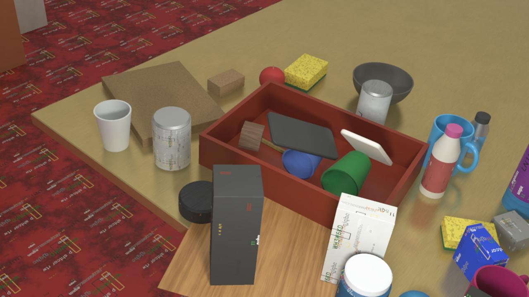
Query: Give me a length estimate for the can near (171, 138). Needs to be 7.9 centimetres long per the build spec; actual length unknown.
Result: Estimated 12.6 centimetres.
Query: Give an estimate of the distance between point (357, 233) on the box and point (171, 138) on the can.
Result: The distance is about 40.5 centimetres.
